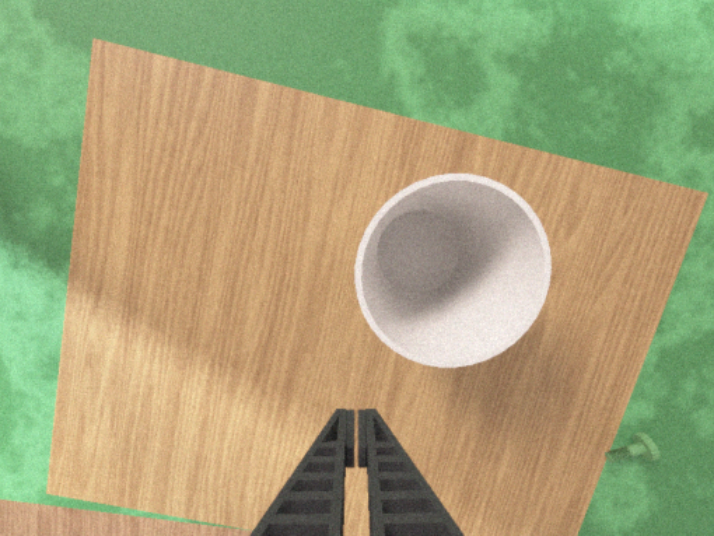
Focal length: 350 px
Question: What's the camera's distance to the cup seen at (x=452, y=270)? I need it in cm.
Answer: 24.9 centimeters.

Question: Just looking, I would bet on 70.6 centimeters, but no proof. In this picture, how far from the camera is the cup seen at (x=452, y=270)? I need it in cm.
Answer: 24.9 centimeters.

